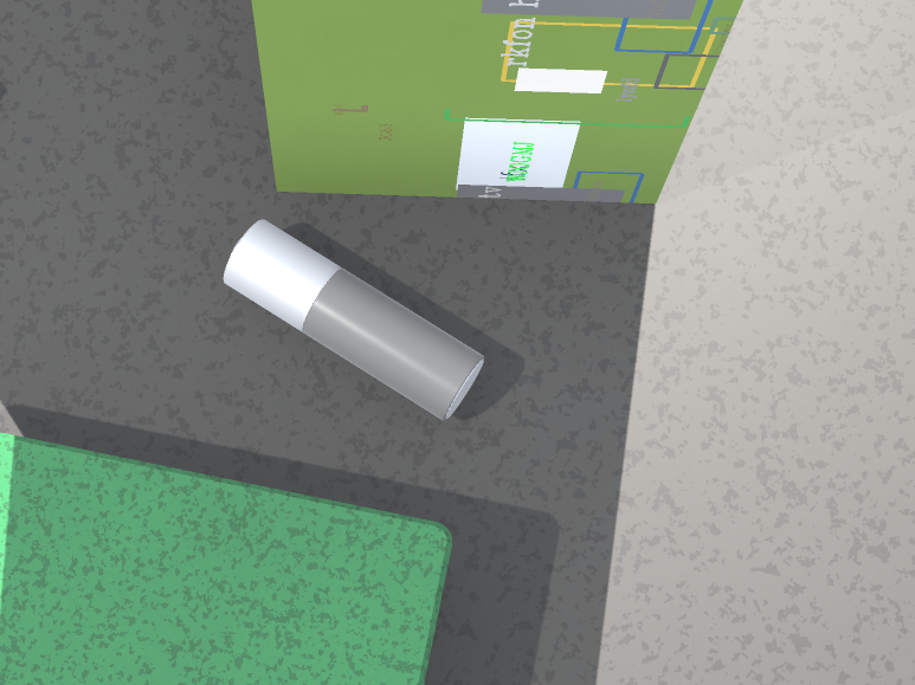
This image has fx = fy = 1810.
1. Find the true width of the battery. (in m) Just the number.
0.014
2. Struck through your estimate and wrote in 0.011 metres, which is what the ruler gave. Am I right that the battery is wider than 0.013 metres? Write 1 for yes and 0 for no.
0
